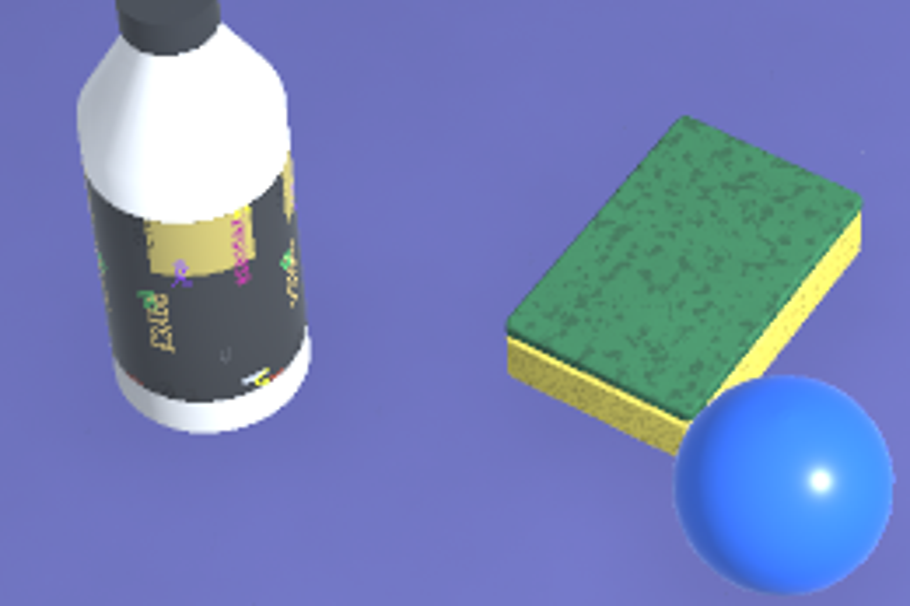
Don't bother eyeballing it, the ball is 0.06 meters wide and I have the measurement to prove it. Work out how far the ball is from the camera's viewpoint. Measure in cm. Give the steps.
Physical size = 6.0 cm (given)
Edge pixels: (673, 485), (890, 485)
Apparent size = 890 - 673 = 217 px
Focal length ~ 4150 px
Depth = focal length * physical size / apparent size = 4150 * 6.0 / 217 = 114.7 cm
